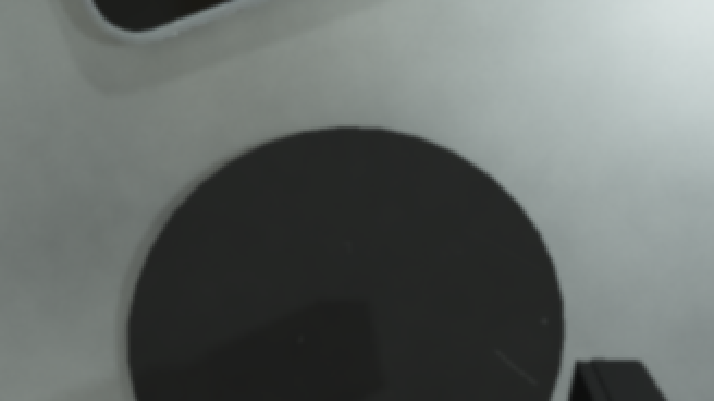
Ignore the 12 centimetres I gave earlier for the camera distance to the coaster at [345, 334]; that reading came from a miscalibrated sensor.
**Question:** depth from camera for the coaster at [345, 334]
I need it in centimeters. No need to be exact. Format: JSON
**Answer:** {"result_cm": 16}

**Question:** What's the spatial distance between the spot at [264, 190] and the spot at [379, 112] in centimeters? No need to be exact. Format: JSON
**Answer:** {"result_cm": 3}

